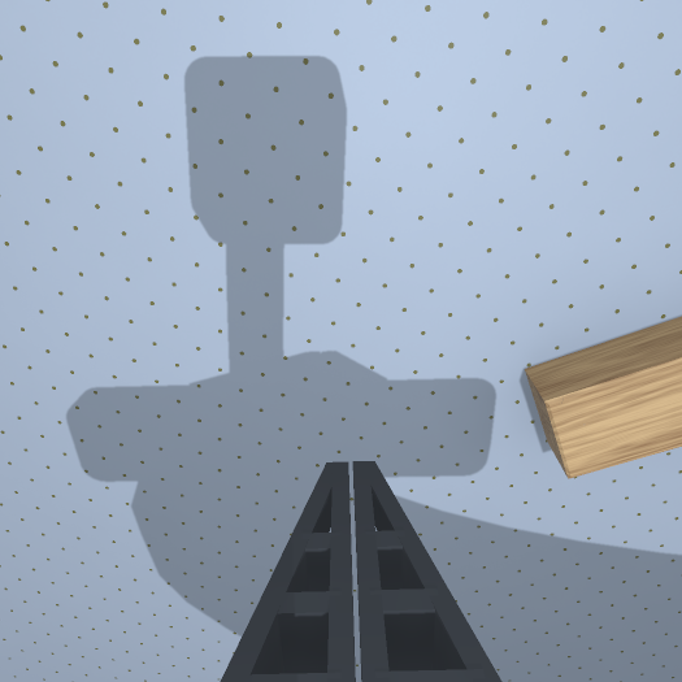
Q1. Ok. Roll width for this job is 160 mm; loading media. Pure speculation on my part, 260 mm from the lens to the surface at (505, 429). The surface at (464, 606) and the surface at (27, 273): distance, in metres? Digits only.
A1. 0.244

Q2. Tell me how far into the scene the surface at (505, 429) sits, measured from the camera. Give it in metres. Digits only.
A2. 0.204

